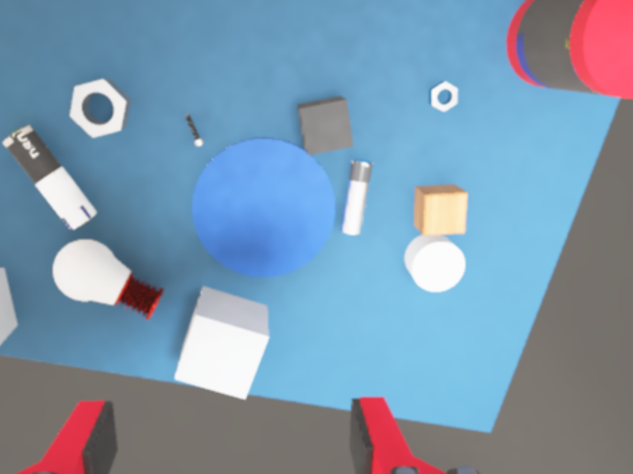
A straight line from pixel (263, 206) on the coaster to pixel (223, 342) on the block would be 0.097 metres long.
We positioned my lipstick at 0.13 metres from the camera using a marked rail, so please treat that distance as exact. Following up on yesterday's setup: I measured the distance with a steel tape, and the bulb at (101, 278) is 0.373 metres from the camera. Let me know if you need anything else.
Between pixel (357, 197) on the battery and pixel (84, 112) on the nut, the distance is 0.185 metres.
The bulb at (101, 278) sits 0.373 metres from the camera.
